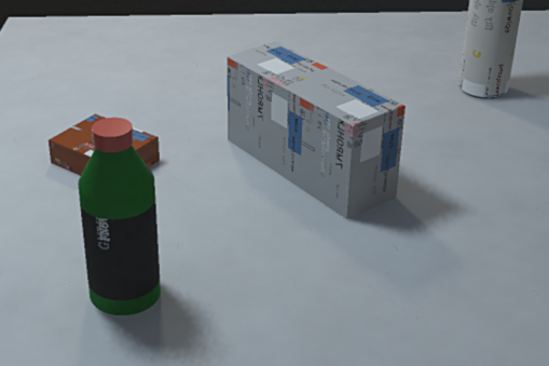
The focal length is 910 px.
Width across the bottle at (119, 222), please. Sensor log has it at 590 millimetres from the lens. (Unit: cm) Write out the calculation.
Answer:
Distance ~ 59.0 cm, as given
Edge pixels: (81, 218), (155, 214)
Size in pixels = sqrt((155 - 81)**2 + (218 - 214)**2) = 74 px
Actual size = distance * size in pixels / focal length = 59.0 * 74 / 910 = 4.8 cm
